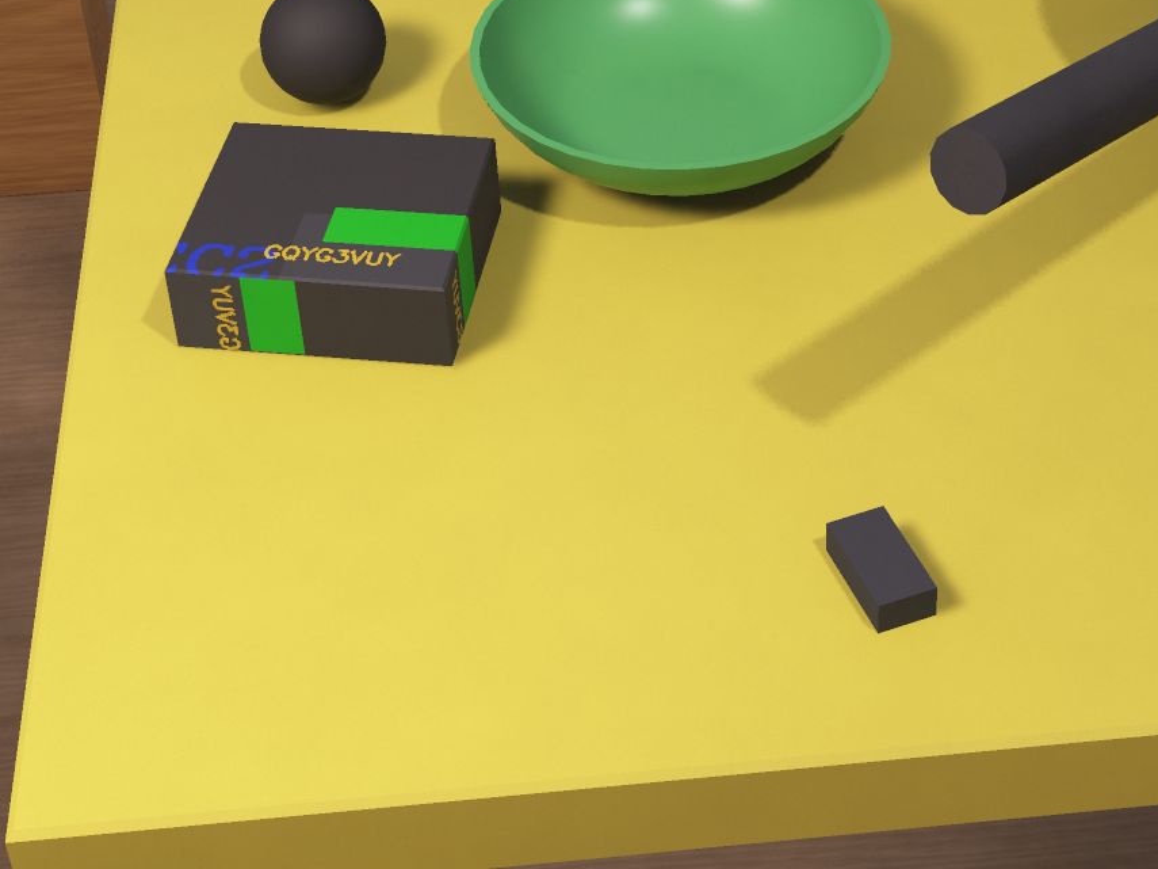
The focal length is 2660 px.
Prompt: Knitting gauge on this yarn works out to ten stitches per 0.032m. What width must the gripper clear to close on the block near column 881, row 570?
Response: 0.018m

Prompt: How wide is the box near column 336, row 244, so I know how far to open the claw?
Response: Looks like 0.087m.

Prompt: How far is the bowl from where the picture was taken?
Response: Depth: 0.857m.

